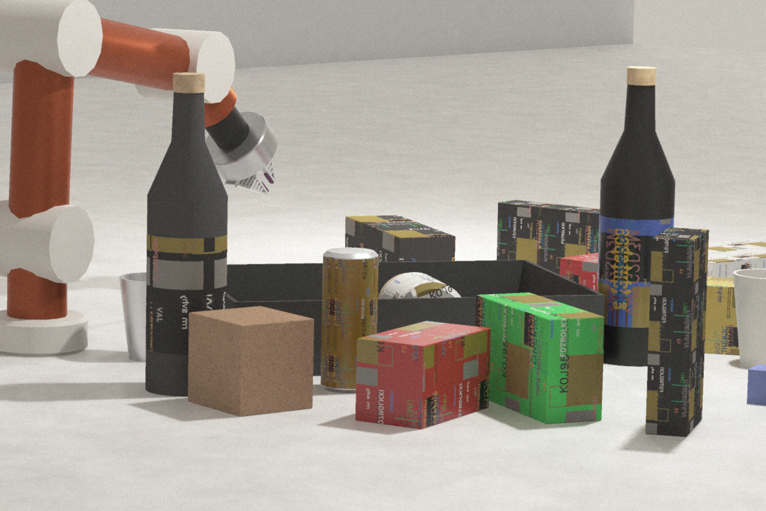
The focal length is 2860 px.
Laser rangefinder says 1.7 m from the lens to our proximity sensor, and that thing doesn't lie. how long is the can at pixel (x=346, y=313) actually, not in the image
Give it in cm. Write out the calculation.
Depth ≈ 271.4 cm
Edge pixels: (348, 392), (350, 248)
Span in pixels = sqrt((350 - 348)^2 + (392 - 248)^2) = 144 px
Actual span = depth * span in pixels / focal length = 271.4 * 144 / 2860 = 13.7 cm
